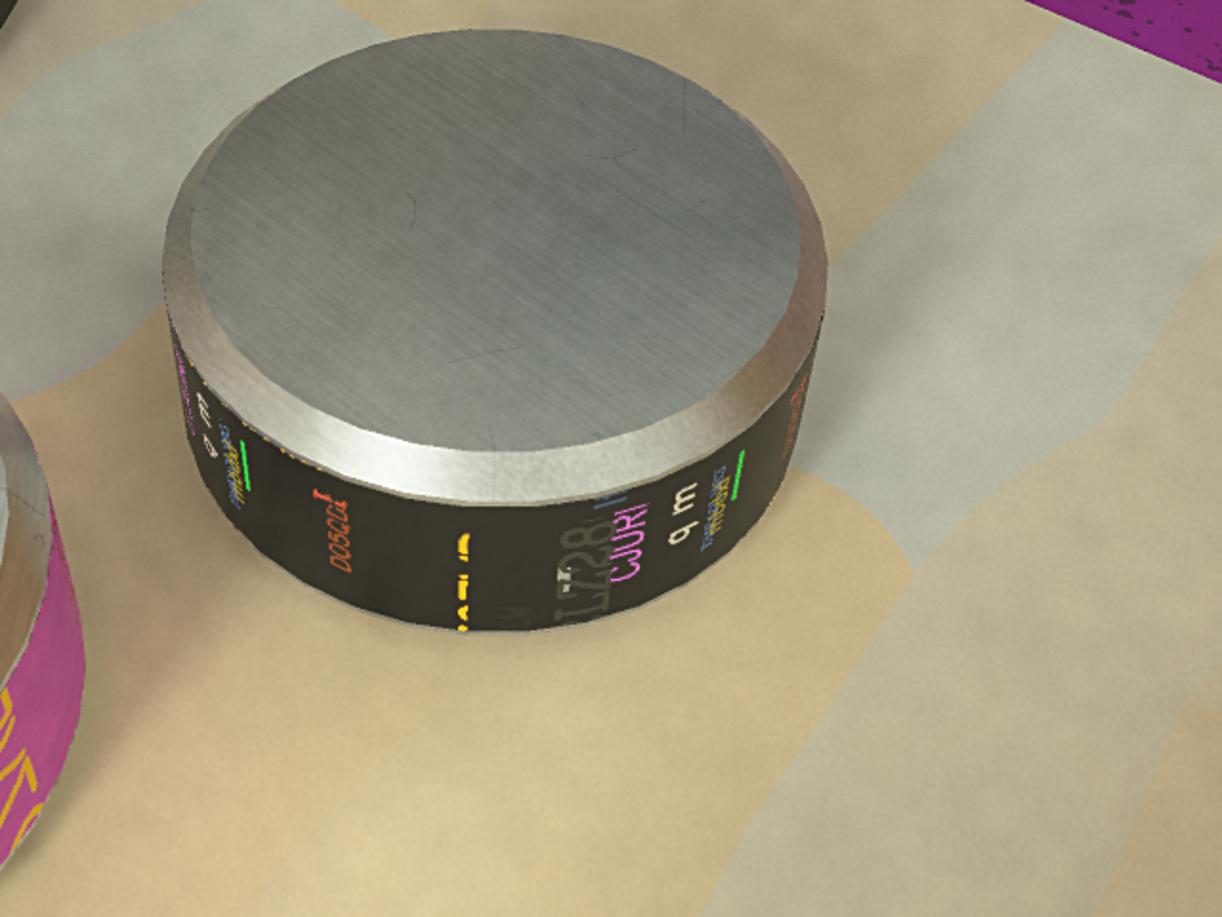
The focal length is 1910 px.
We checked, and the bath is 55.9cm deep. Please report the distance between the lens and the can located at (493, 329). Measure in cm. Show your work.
Actual span ≈ 7.9 cm
Endpoints: (170, 332), (818, 332)
Span in the image = 818 - 170 = 648 px
Distance = focal length * actual span / span in the image = 1910 * 7.9 / 648 = 23.3 cm
